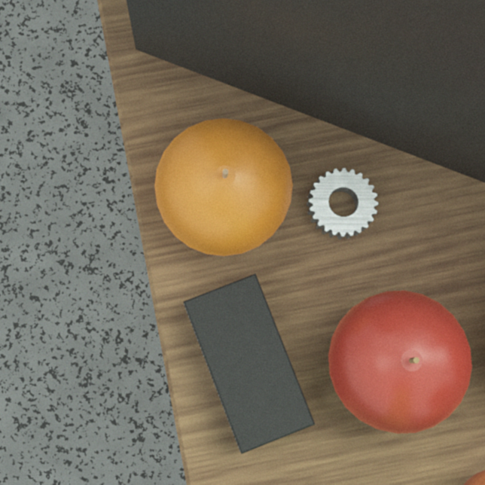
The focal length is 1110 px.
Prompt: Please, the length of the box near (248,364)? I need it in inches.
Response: 2.9 inches

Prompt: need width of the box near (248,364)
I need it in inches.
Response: 1.4 inches

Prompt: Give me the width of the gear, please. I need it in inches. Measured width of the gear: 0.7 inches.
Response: 0.7 inches

